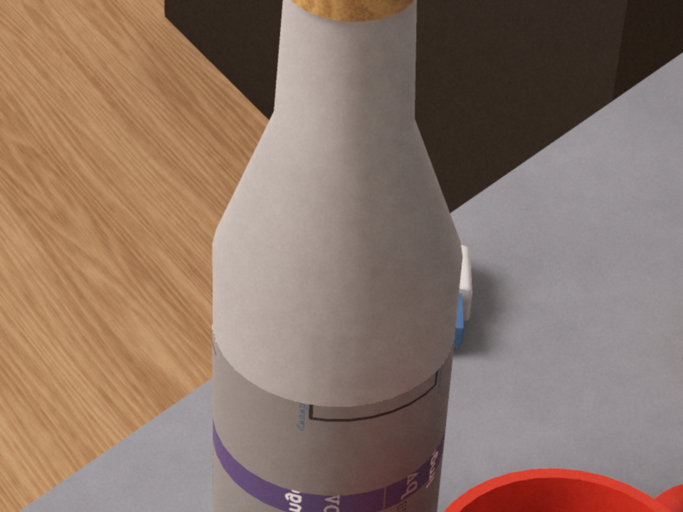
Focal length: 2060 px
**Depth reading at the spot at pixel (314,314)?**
About 46.9 centimetres

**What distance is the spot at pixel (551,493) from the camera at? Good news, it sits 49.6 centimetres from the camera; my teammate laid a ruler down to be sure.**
49.6 centimetres

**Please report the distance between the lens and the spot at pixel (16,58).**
About 216.3 centimetres

